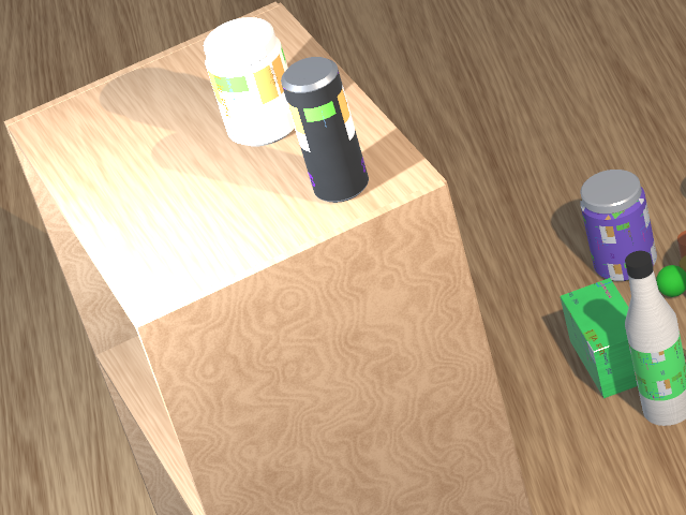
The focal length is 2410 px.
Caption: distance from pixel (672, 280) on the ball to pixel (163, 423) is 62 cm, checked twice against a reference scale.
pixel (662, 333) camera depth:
224 cm
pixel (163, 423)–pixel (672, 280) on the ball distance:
62 cm
